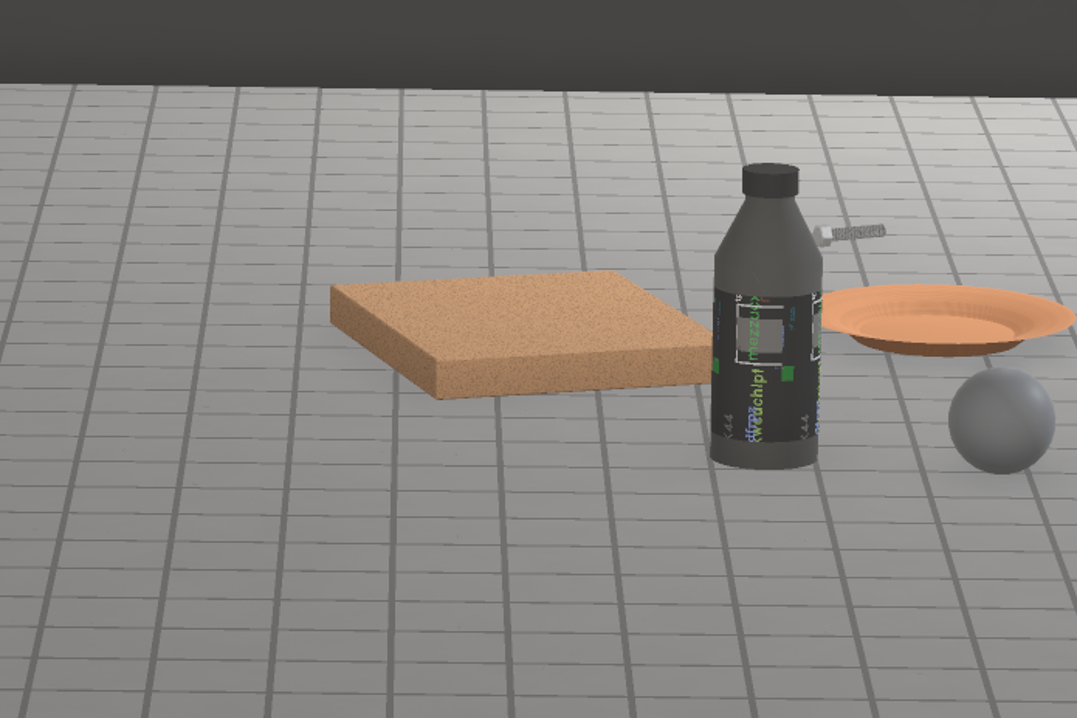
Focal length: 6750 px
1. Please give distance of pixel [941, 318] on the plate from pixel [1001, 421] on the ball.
0.39m.
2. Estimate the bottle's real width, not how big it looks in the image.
0.06m.
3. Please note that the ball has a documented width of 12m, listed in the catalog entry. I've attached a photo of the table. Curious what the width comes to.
I think there's been a mix-up: it looks like 0.06m, not 12m.
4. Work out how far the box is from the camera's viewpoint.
3.77m.
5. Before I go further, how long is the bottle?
0.16m.
